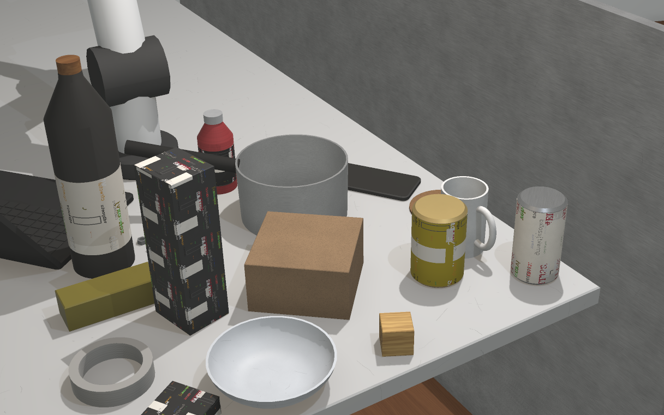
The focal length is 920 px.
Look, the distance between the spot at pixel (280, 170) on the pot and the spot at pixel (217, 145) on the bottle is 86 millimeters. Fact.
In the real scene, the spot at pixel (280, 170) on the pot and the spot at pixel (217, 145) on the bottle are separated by 86 millimeters, point to point.
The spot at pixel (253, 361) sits 888 millimeters from the camera.
